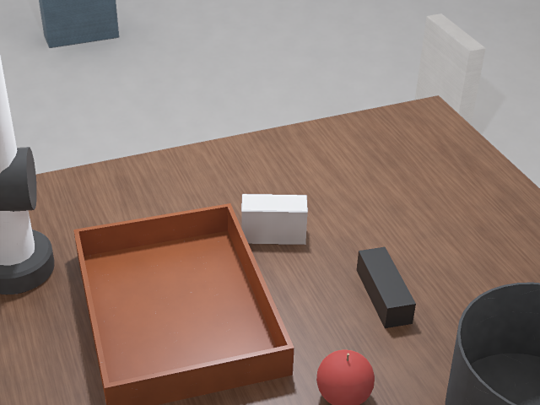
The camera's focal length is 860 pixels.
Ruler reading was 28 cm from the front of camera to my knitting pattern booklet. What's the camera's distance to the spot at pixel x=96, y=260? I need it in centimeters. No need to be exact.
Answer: 117
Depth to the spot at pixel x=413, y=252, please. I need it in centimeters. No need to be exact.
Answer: 120
